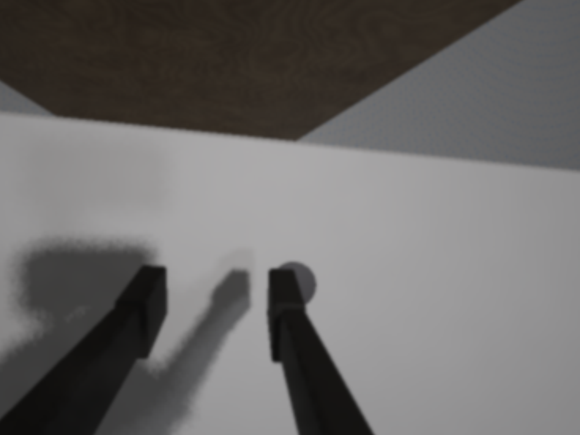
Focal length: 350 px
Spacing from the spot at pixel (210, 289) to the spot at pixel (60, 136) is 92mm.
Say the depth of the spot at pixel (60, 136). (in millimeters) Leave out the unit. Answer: 135
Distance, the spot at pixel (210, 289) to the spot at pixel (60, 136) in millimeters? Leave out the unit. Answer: 92
